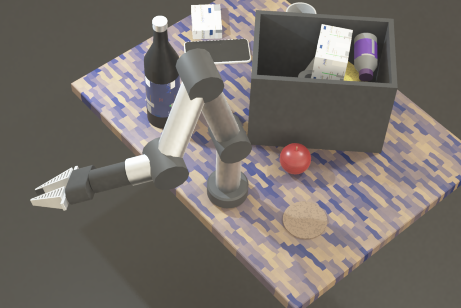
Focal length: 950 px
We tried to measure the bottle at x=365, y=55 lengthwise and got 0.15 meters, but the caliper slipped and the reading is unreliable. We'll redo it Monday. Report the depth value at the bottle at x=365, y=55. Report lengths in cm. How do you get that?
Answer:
True span ≈ 10.9 cm
Edge pixels: (365, 32), (365, 81)
Span in pixels = 81 − 32 = 49 px
Distance from the camera = focal length × true span / span in pixels = 950 × 10.9 / 49 = 211.3 cm
